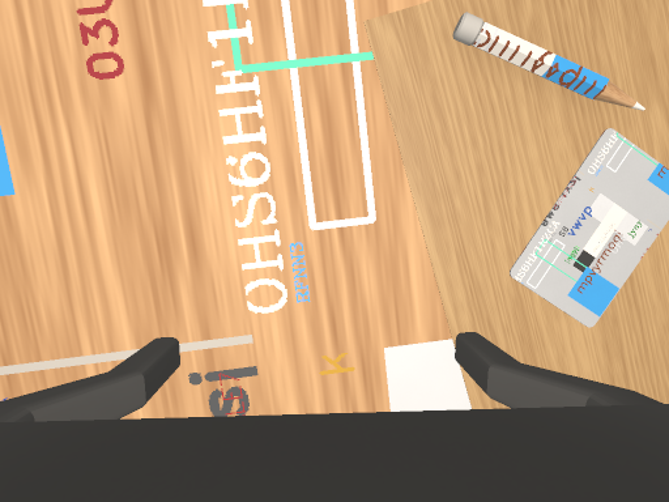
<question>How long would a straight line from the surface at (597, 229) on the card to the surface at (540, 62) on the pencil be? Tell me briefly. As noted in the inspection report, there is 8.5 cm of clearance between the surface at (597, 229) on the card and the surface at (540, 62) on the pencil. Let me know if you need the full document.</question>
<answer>You said it's 8.5 cm.</answer>
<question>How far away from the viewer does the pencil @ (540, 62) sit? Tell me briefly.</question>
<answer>The camera is 14.7 cm from the pencil @ (540, 62).</answer>
